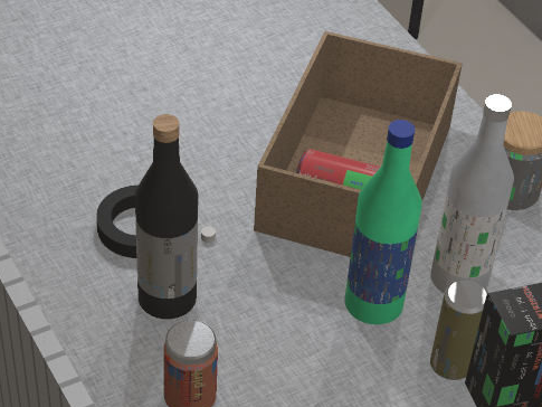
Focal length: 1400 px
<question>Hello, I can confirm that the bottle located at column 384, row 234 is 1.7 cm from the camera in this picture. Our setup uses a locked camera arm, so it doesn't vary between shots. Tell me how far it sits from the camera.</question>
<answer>1.7 cm can't be right. It looks like about 1.7 m.</answer>
